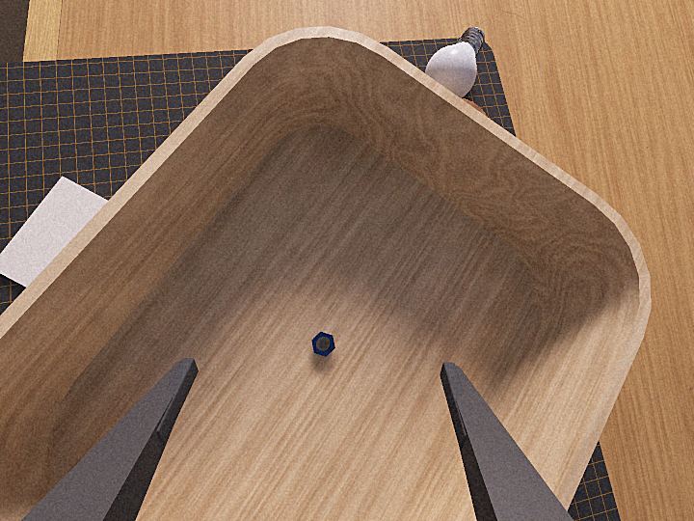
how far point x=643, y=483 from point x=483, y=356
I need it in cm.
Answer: 13.3 cm
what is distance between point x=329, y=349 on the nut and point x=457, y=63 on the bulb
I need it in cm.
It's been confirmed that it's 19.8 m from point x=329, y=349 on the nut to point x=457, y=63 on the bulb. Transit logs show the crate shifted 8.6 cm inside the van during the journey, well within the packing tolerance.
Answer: That 19.8 m doesn't fit this picture. I'd estimate 19.8 cm.
